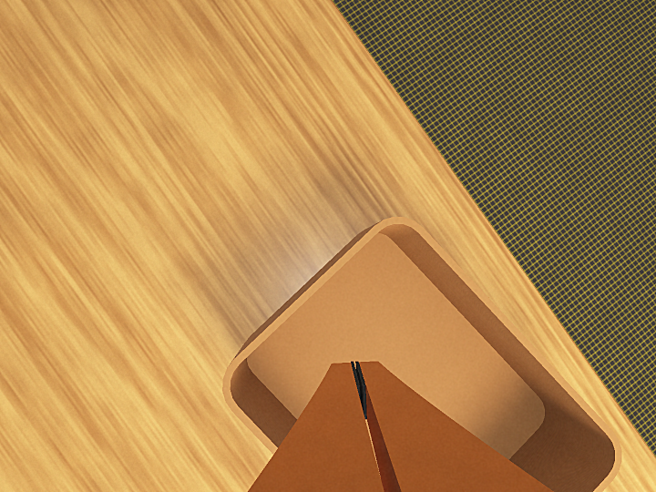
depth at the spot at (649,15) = 122 cm
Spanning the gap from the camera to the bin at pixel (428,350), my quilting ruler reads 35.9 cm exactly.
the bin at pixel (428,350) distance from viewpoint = 35.9 cm
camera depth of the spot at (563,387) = 28.2 cm
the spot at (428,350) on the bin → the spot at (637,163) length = 135.3 cm
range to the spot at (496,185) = 124.2 cm
